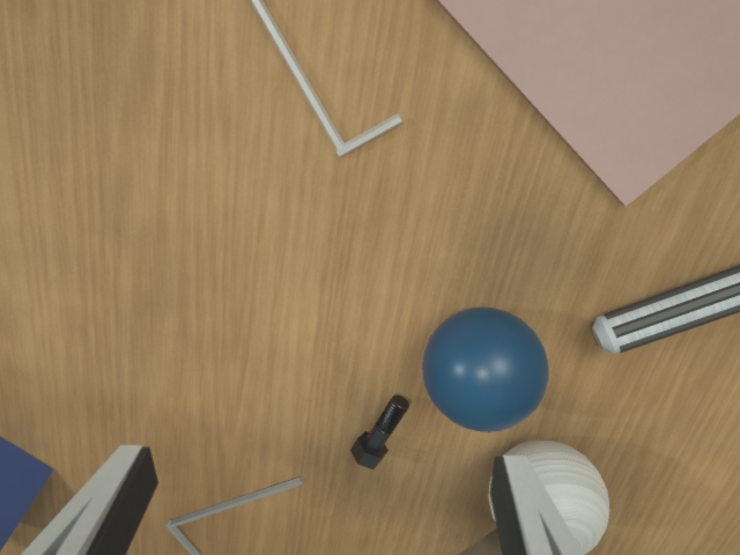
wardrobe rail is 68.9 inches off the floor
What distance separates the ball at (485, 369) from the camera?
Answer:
7 inches
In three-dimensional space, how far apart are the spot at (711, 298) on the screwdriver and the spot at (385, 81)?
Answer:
5.2 inches
